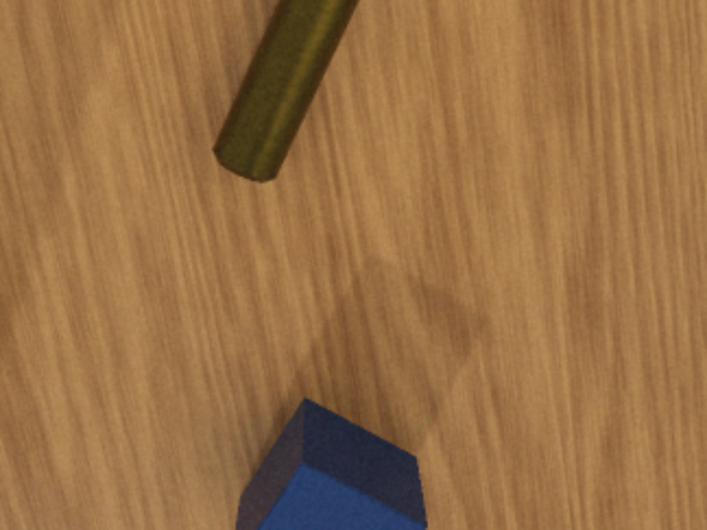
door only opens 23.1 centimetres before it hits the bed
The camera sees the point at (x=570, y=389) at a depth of 19.9 centimetres.
